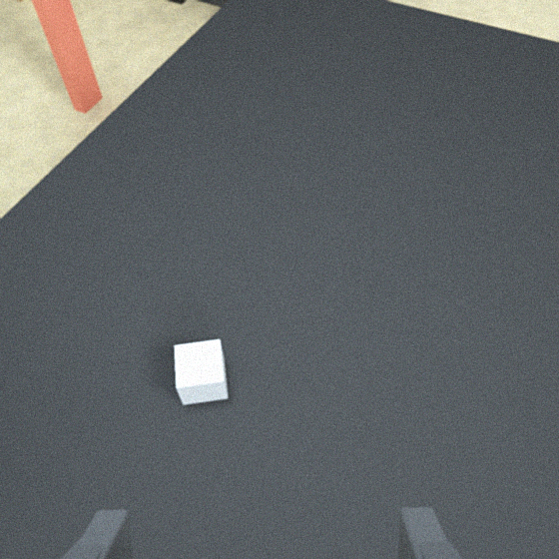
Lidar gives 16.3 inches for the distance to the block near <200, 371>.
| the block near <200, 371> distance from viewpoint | 16.3 inches |
